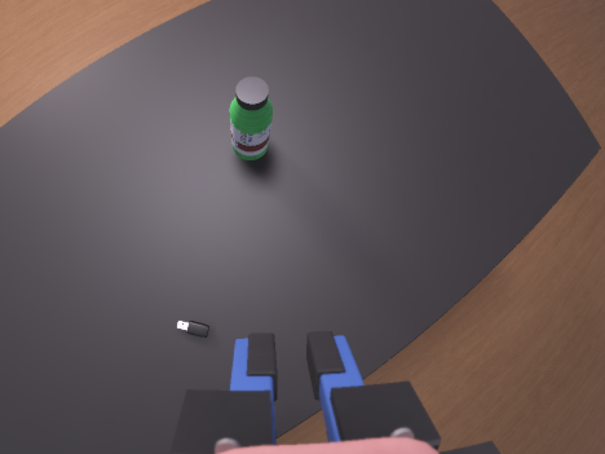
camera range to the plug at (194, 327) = 391 mm
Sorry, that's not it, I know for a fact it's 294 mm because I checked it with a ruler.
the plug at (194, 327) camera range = 294 mm
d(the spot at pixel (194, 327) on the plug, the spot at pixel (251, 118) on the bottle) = 171 mm
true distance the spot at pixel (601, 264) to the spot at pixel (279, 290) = 1516 mm
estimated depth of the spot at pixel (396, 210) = 349 mm
